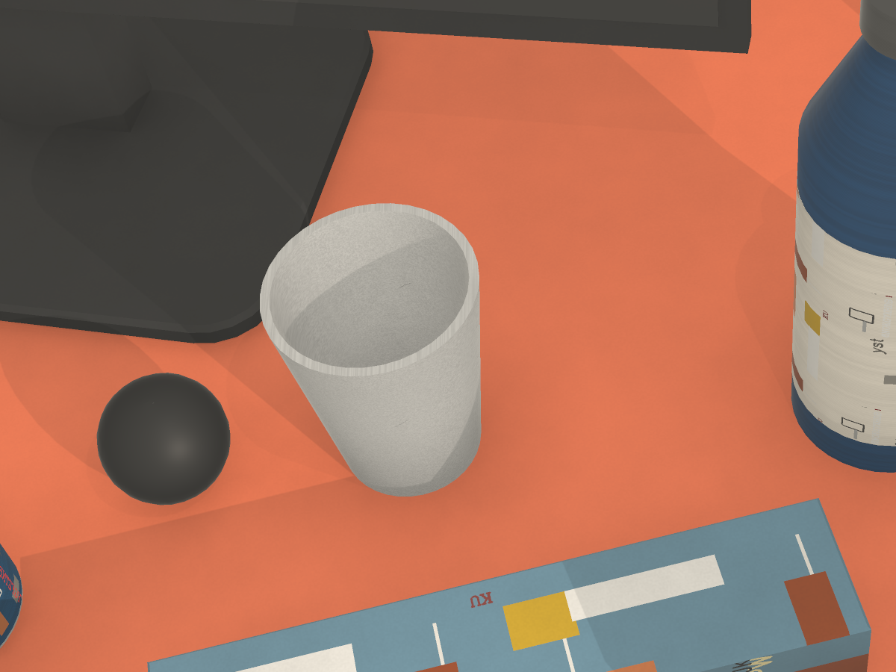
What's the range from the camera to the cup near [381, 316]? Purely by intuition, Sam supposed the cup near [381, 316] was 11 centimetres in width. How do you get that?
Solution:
True size ≈ 6.1 cm
Opposite edges: (277, 351), (479, 348)
Size in pixels = √((479 − 277)² + (351 − 348)²) = 202 px
Focal length ≈ 1660 px
Depth = focal length × true size ÷ size in pixels = 1660 × 6.1 ÷ 202 = 50.1 cm
